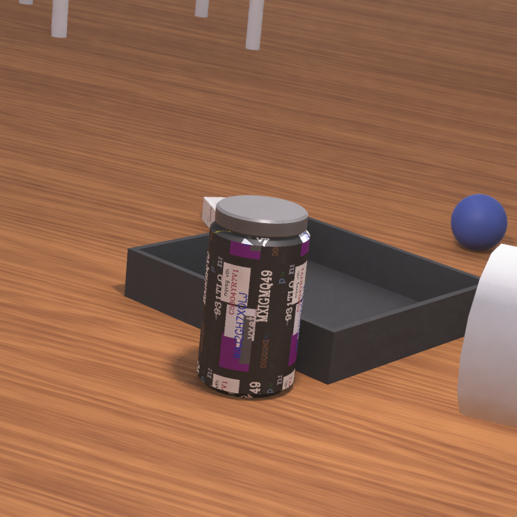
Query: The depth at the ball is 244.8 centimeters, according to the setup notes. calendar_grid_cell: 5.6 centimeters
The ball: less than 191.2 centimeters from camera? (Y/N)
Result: N
